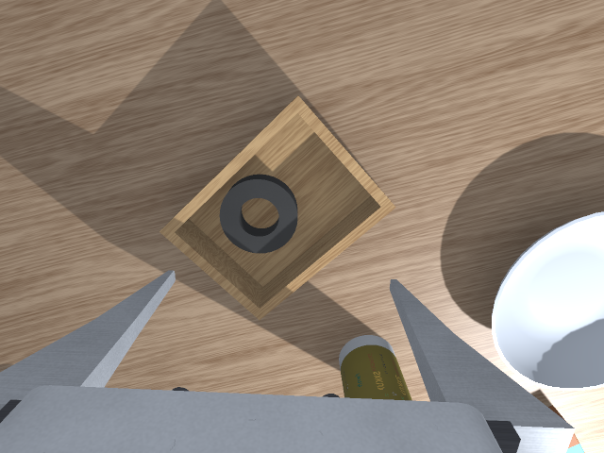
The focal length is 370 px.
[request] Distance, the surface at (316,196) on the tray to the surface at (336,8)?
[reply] Approximately 13.9 cm
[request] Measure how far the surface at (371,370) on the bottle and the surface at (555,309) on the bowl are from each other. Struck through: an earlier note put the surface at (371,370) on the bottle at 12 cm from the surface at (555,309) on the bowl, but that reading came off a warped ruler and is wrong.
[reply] Approximately 18.6 cm
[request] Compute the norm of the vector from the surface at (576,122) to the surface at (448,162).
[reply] Approximately 10.2 cm
